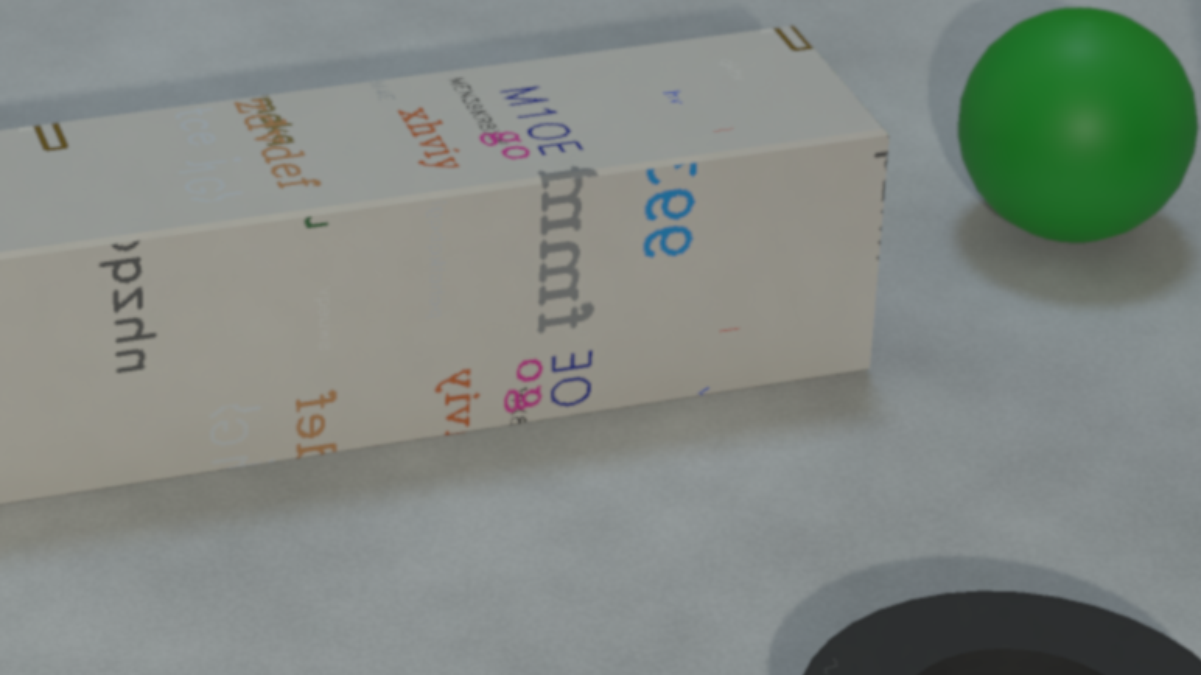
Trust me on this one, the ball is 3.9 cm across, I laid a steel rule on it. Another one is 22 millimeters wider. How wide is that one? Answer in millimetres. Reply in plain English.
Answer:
That comes to 61 millimeters.
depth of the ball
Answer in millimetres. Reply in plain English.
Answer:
585 millimeters.
